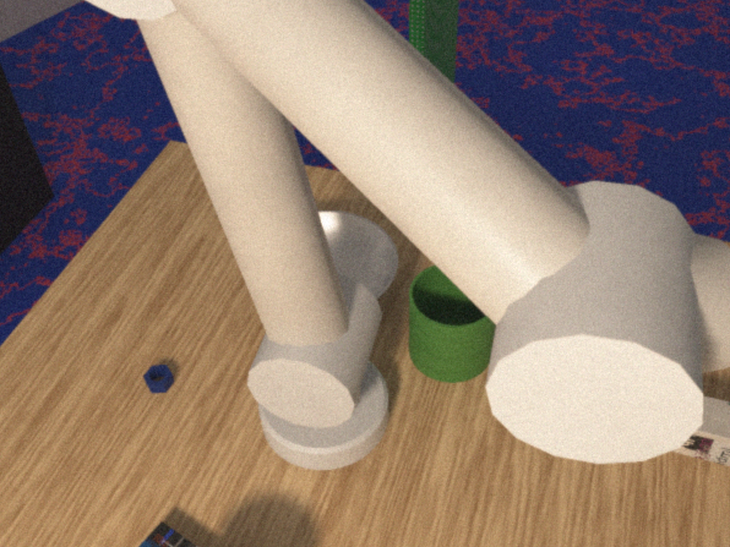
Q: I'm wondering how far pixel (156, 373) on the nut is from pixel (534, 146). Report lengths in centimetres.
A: 201.5 cm
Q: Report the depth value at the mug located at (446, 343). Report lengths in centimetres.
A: 76 cm
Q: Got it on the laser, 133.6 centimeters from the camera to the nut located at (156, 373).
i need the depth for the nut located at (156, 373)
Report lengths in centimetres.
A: 133.6 cm
